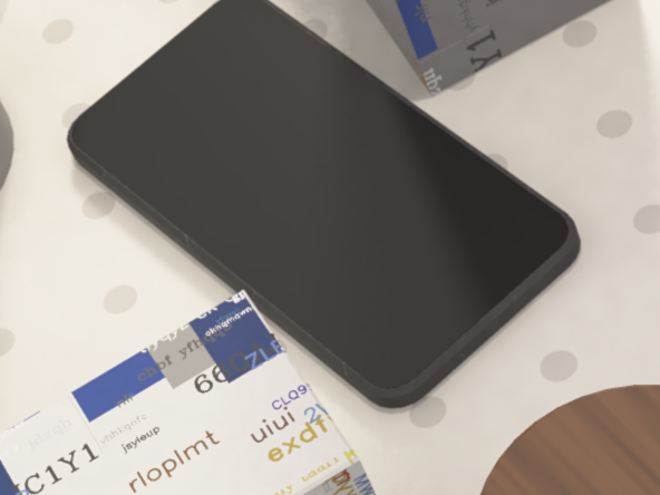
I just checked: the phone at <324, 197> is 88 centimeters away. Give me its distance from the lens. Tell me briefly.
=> The camera is 88 centimeters from the phone at <324, 197>.
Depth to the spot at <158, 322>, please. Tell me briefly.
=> 88 centimeters from the camera.
